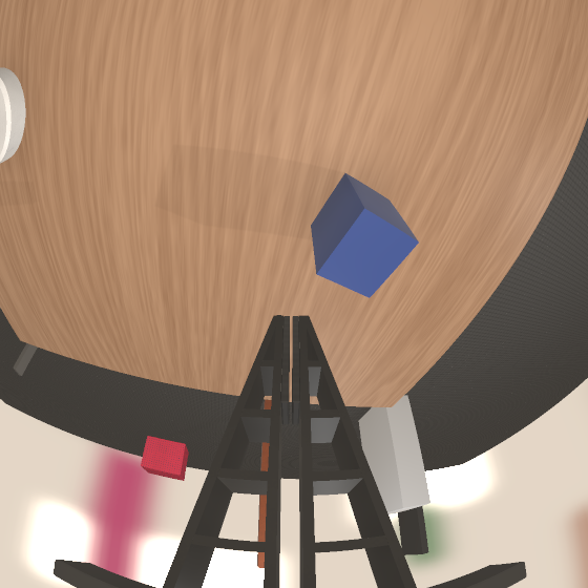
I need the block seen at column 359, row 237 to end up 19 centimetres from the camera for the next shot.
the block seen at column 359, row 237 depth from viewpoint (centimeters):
14
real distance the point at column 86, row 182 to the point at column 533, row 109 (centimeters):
35
